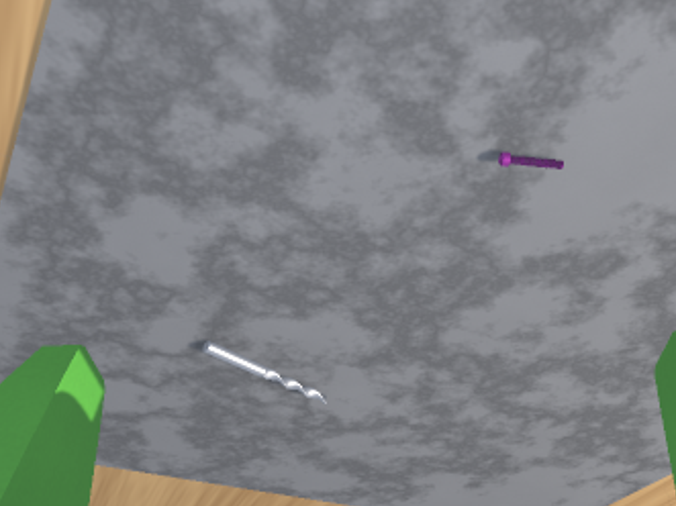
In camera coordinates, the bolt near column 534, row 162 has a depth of 8.7 in.
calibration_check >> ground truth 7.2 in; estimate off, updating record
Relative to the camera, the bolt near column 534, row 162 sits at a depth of 7.2 in.
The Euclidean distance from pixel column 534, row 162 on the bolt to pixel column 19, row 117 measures 5 in.
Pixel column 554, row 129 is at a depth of 7 in.
